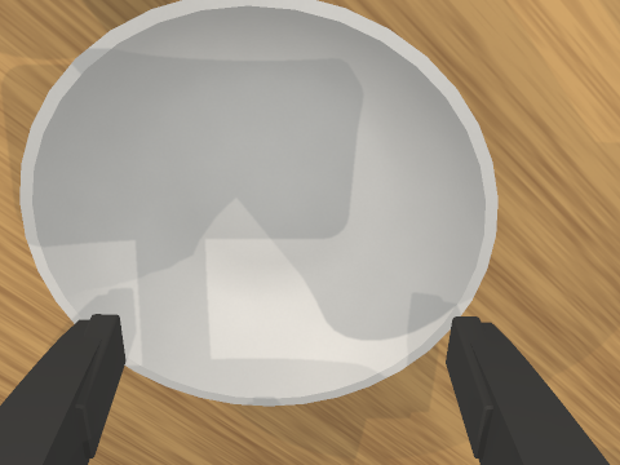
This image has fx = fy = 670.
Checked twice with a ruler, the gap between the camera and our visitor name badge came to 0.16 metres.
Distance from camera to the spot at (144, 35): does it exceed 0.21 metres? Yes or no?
no
